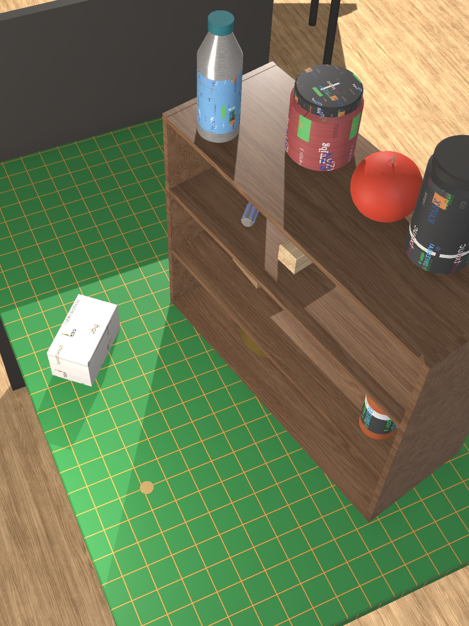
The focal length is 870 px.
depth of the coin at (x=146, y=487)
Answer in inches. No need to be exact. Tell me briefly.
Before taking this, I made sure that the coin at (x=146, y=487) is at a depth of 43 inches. The depth of the coin at (x=146, y=487) is 43 inches.
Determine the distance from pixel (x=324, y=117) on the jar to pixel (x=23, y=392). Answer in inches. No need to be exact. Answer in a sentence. Measured in 3D, the distance from pixel (x=324, y=117) on the jar to pixel (x=23, y=392) is 49 inches.
